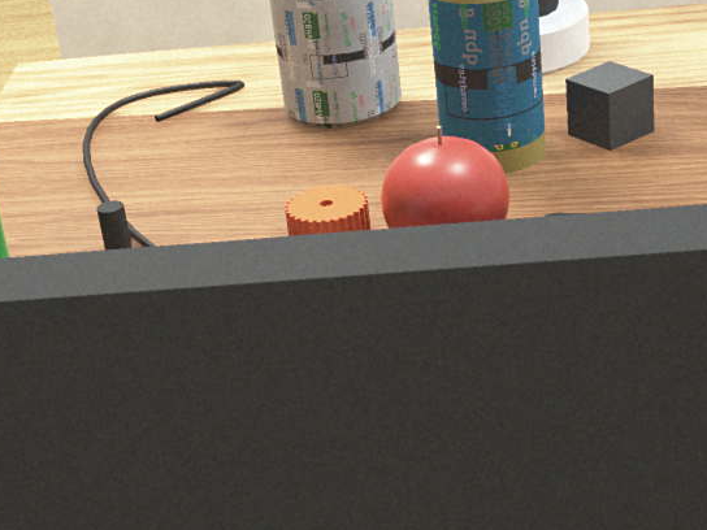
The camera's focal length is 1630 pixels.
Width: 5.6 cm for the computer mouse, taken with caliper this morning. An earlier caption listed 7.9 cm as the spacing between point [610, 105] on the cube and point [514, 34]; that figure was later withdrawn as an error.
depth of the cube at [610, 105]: 98 cm
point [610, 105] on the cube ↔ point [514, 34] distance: 8.1 cm
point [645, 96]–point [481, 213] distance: 19.3 cm
